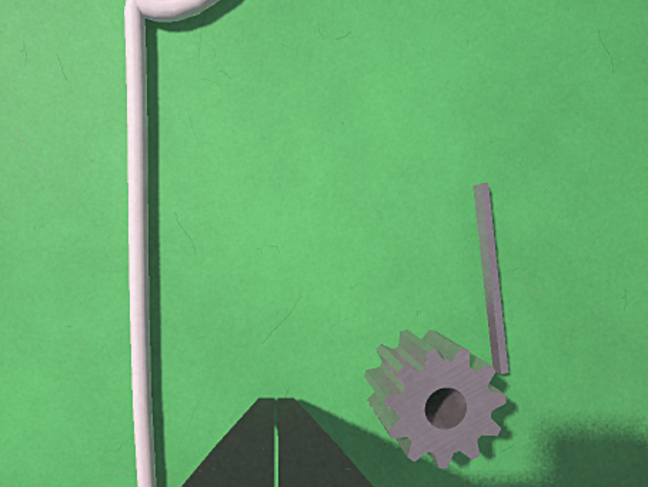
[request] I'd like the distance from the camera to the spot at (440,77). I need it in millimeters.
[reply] That's 151 millimetres.
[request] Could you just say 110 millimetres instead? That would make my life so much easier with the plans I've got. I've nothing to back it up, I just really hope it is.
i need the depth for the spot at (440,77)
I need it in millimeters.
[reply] It's roughly 151 millimetres from the lens.
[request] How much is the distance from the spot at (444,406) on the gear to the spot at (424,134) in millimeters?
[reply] My estimate is 93 millimetres.
